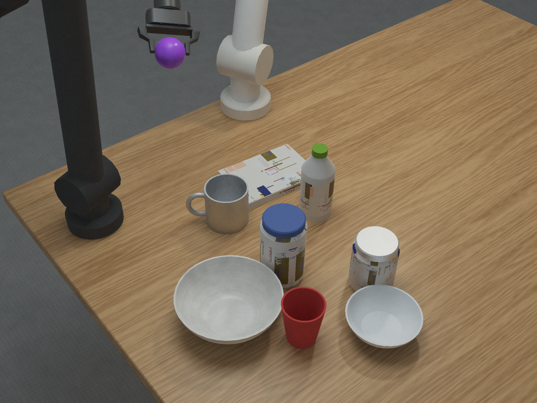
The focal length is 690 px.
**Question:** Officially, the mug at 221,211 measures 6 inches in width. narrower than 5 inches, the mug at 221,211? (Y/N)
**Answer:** N

